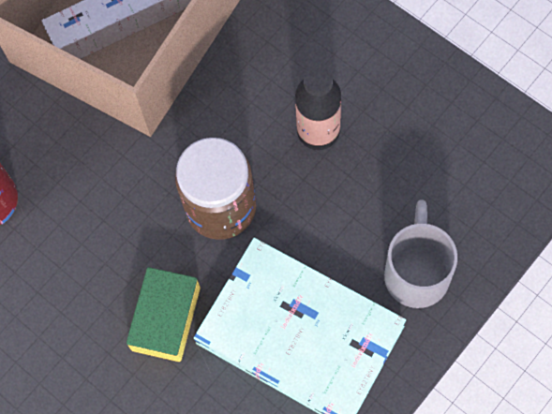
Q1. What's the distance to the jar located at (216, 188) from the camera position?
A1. I'd estimate 119.7 cm.

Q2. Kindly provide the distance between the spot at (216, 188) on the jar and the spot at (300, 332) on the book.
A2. Close to 17.9 cm.

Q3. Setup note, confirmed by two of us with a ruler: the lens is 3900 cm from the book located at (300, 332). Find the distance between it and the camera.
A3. 3900 cm can't be right. It looks like about 123.4 cm.

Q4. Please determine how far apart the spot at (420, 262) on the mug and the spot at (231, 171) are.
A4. Roughly 23.8 cm.

